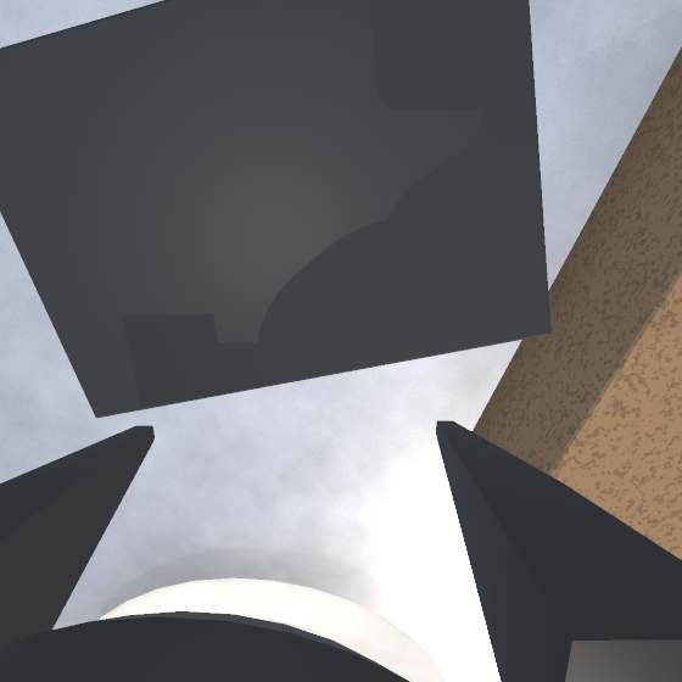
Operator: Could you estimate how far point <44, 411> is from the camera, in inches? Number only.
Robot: 10
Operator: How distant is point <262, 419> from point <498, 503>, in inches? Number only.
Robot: 7
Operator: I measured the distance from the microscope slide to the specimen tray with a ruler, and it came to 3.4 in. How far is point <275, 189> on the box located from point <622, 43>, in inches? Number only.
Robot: 6.3
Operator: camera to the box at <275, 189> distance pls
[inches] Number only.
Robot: 4.9
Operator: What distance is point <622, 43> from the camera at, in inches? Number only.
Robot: 7.2
